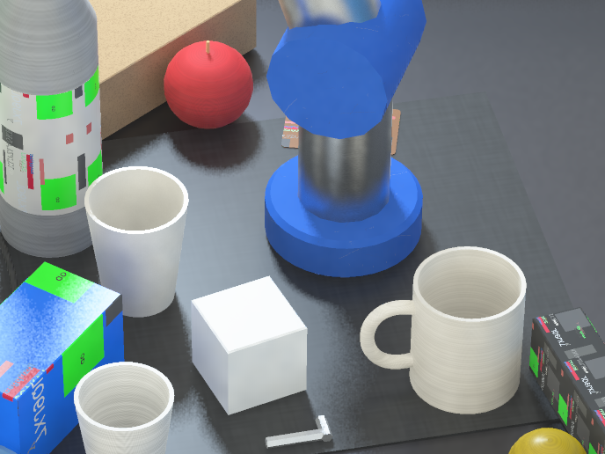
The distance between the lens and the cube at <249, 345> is 7.9 feet.
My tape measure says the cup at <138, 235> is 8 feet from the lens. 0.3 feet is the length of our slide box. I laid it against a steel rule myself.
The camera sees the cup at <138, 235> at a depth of 8 feet.
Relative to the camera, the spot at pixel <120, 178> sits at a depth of 8.2 feet.
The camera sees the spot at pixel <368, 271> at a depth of 8.3 feet.
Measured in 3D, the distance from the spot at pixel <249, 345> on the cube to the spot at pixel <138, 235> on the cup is 0.4 feet.
